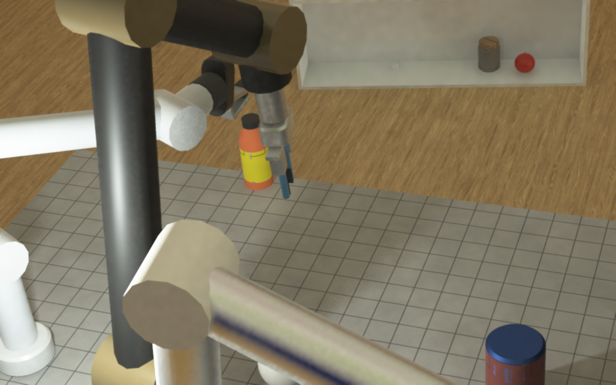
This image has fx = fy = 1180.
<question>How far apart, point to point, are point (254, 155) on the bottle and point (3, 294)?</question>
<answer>0.5 m</answer>
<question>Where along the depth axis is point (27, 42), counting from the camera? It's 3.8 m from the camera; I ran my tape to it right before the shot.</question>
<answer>3.8 m</answer>
